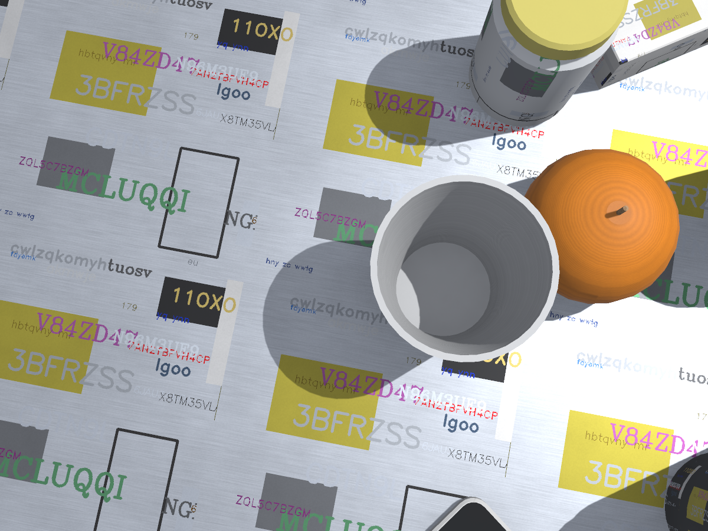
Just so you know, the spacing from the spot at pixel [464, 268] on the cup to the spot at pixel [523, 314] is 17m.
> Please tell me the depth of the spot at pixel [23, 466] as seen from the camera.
0.44m
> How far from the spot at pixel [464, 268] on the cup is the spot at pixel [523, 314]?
That 17m doesn't fit this picture. I'd estimate 0.079m.
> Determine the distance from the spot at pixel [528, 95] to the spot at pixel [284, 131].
0.141m
